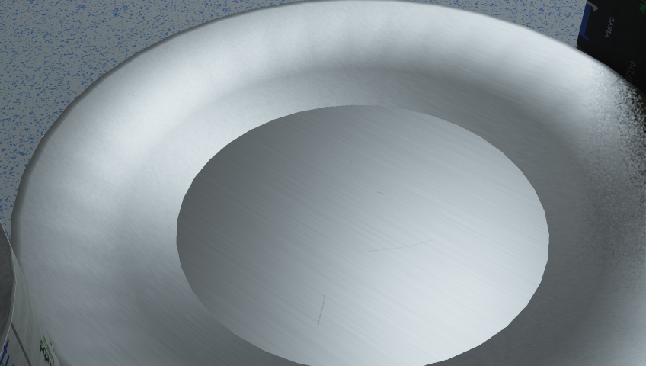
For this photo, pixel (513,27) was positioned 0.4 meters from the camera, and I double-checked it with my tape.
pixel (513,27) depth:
0.4 meters
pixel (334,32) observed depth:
0.415 meters
